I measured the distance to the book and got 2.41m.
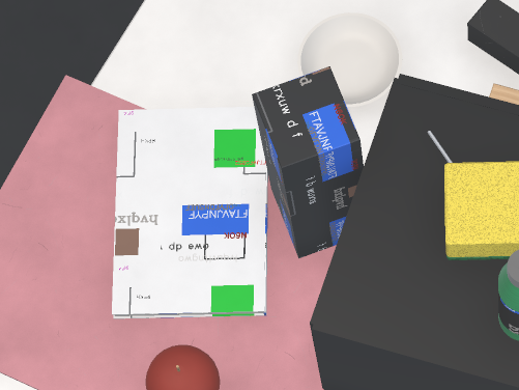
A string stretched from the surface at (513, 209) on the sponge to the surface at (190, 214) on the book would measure 0.36m.
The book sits 2.41m from the camera.
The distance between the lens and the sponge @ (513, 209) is 2.19m.
